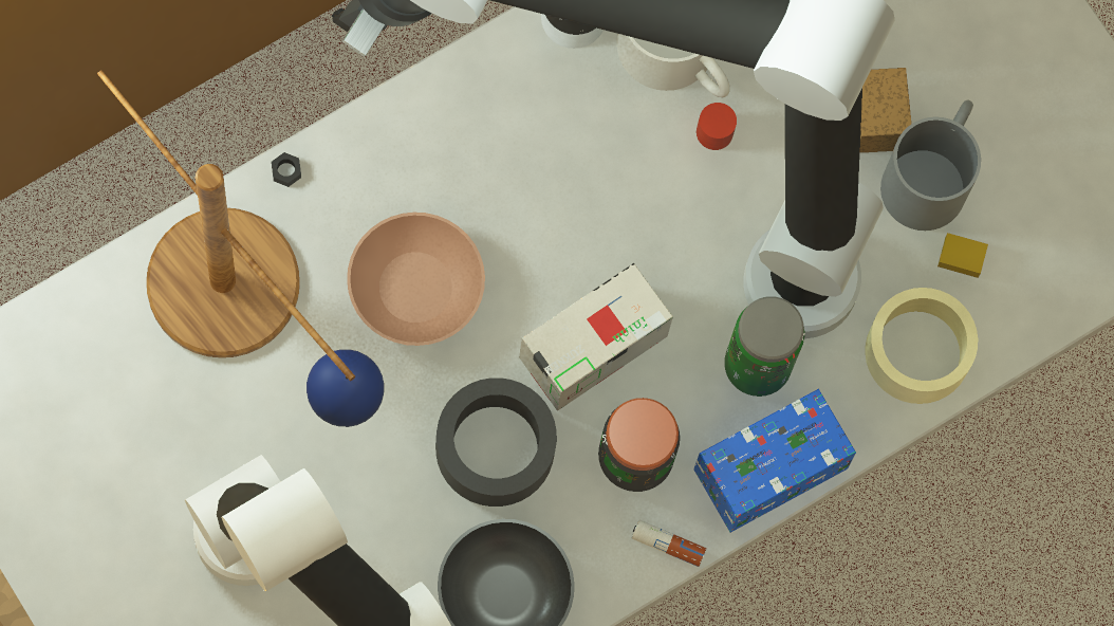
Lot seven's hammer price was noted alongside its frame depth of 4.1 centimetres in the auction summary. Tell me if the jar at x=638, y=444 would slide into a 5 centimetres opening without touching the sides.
no
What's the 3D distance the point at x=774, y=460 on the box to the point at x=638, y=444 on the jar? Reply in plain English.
12 centimetres or so.
